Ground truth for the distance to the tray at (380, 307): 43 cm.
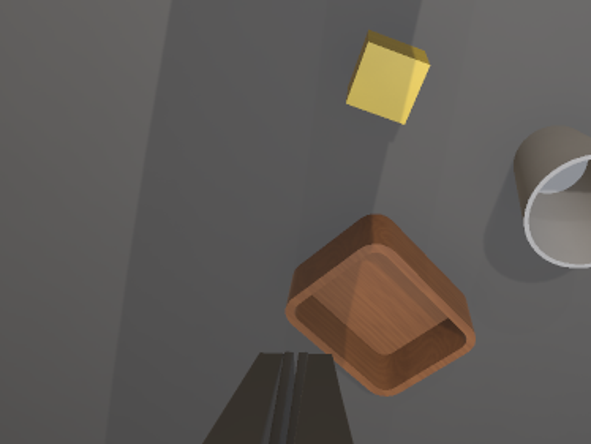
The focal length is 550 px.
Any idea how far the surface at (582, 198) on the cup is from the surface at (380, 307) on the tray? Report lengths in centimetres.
16.8
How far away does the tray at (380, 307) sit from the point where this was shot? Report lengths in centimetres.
43
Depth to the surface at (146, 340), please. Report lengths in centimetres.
47.8
